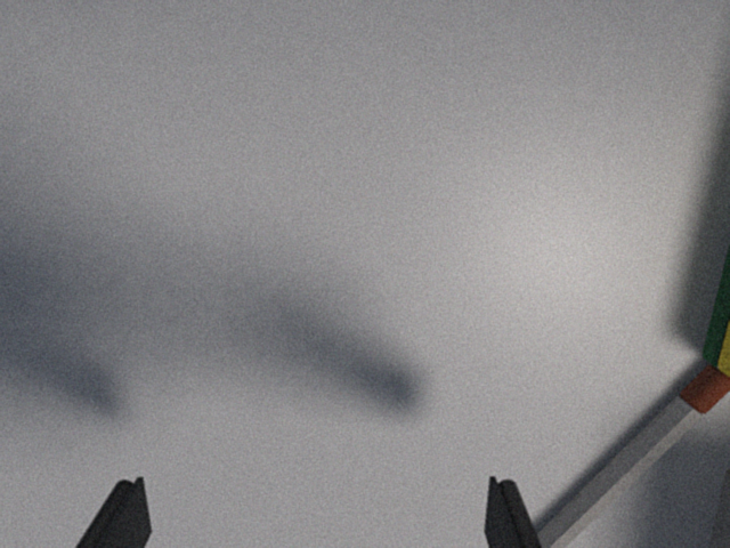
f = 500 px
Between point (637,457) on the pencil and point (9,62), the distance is 8 inches.
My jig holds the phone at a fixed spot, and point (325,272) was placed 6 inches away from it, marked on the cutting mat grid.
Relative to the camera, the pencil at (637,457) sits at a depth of 7 inches.
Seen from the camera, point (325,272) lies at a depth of 6 inches.
